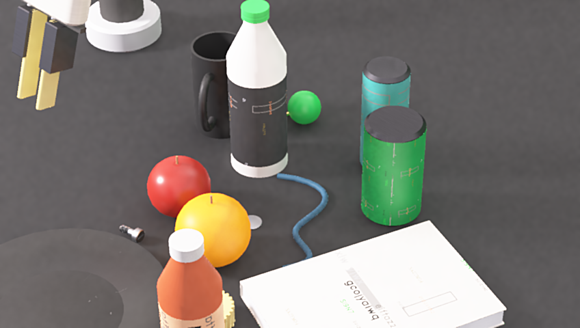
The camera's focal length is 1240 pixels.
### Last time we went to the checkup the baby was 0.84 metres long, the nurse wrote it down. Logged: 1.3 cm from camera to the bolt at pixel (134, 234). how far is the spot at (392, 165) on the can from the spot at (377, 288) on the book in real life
0.14 metres

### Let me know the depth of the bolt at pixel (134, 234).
1.3 cm can't be right. It looks like about 1.34 metres.

